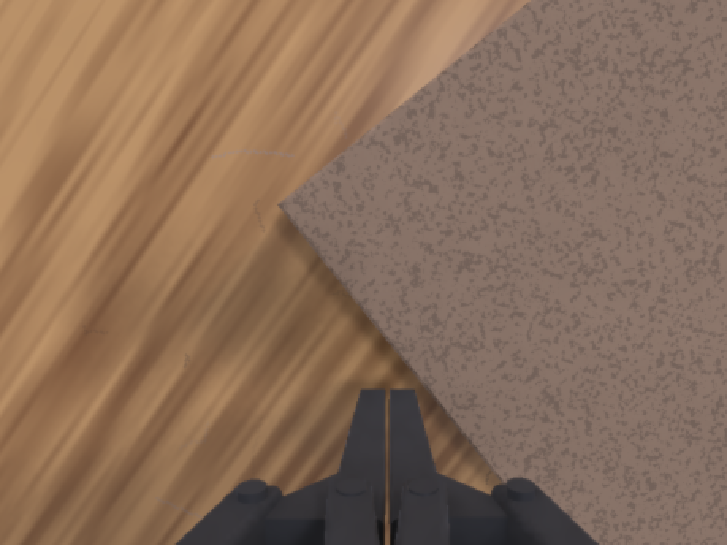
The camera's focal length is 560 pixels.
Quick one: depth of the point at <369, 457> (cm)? 10 centimeters
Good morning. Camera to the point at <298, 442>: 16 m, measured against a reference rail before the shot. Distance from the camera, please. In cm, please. It looks closer to 16.1 centimeters, so I'd double-check that 16 m.
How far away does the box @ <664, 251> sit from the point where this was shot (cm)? 13.1 centimeters
